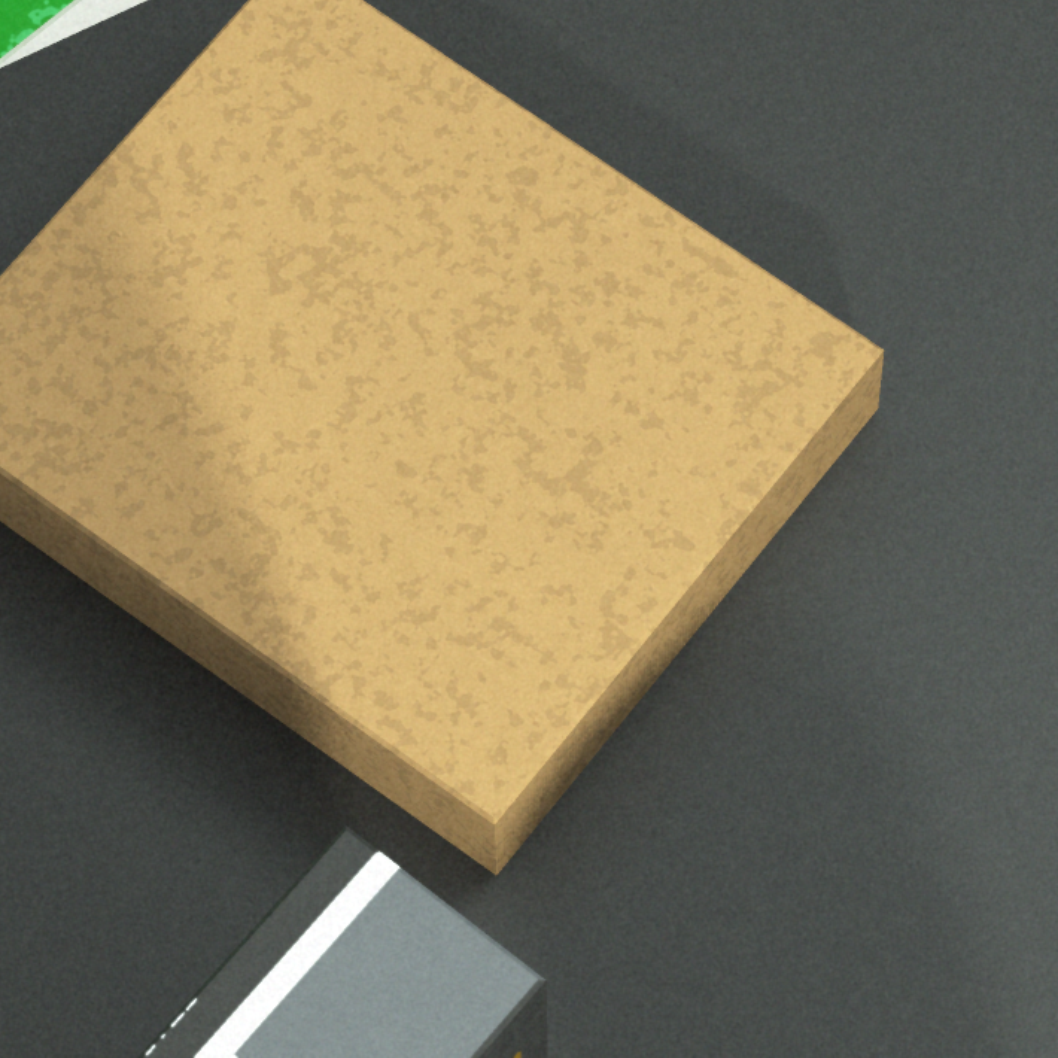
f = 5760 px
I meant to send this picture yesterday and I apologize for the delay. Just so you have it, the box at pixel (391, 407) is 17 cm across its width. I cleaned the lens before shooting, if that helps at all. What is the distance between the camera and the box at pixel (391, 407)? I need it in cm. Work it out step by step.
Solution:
Physical size ~ 17.0 cm (your figure)
Endpoints: (85, 180), (702, 621)
Apparent size = sqrt((702 - 85)**2 + (621 - 180)**2) = 758 px
Distance from the camera = focal length * physical size / apparent size = 5760 * 17.0 / 758 = 129.2 cm
